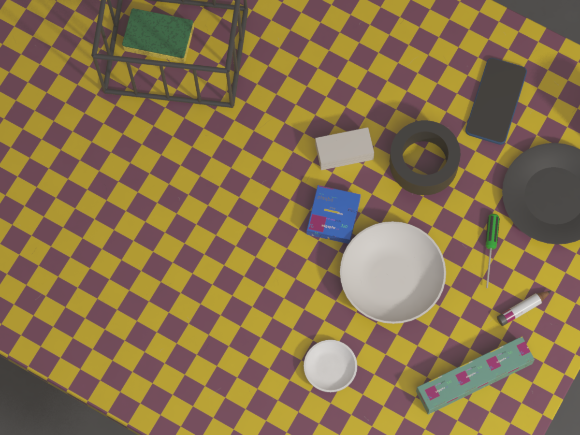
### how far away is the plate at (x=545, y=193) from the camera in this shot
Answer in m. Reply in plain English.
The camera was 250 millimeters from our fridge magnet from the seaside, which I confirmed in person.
The range from the camera to the plate at (x=545, y=193) is 2.94 metres.

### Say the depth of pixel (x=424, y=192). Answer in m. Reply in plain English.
The z-distance from the camera to pixel (x=424, y=192) is 2.93 metres.

